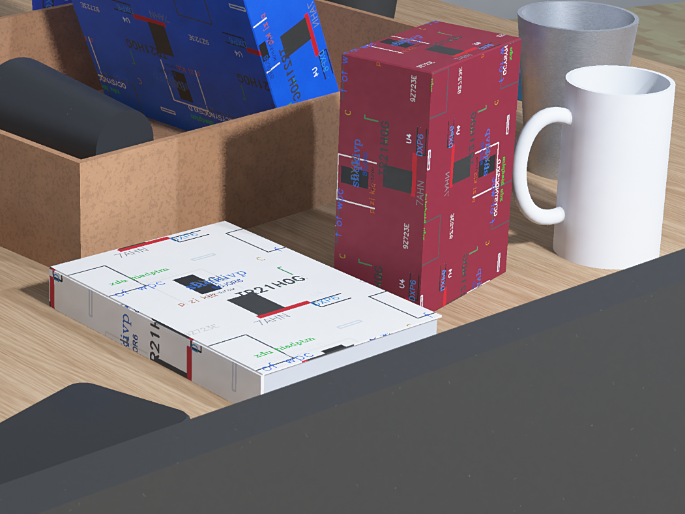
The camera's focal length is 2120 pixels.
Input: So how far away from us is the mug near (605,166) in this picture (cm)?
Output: About 131.2 centimetres.
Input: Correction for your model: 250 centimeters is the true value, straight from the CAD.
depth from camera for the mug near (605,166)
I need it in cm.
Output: Depth: 250 centimetres.
